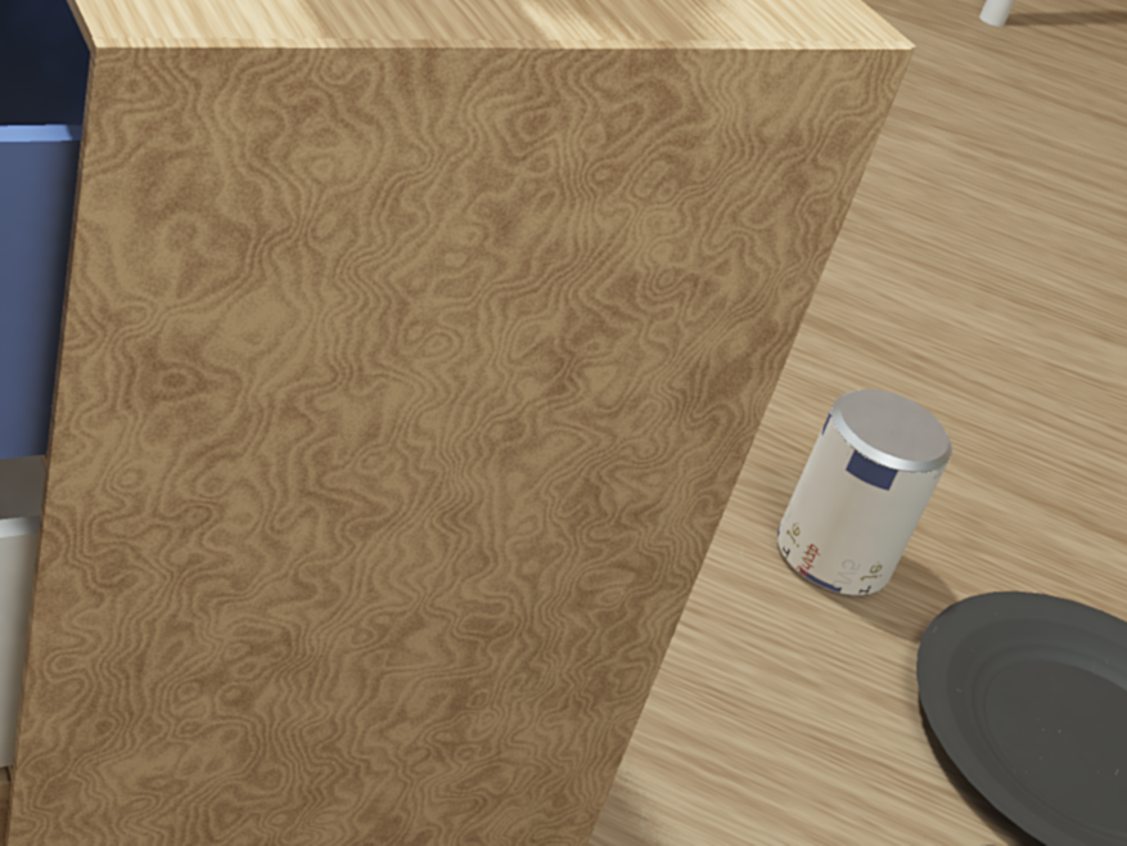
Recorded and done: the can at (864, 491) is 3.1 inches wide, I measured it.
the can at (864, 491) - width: 3.1 inches
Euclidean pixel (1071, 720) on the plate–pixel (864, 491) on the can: 7.7 inches
